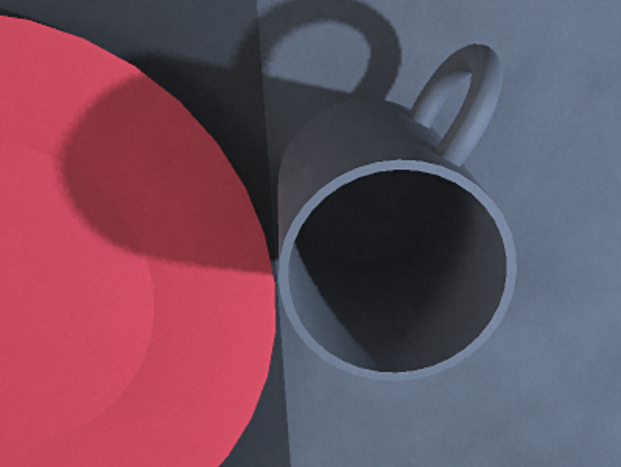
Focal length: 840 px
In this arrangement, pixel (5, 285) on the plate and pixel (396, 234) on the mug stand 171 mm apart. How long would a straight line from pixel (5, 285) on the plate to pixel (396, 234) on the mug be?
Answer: 171 mm
